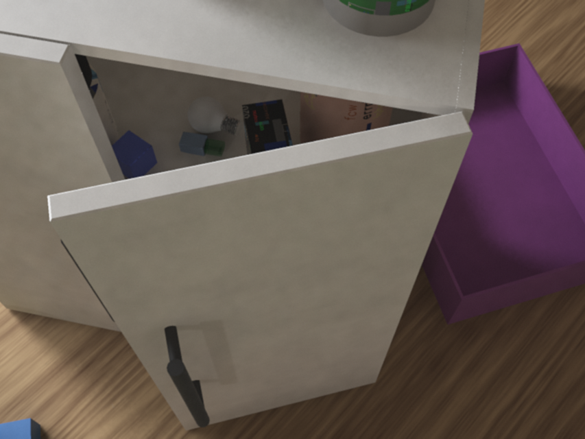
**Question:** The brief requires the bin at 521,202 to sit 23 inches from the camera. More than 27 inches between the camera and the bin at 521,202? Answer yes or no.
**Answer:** Yes

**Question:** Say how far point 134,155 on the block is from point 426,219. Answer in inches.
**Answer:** 10

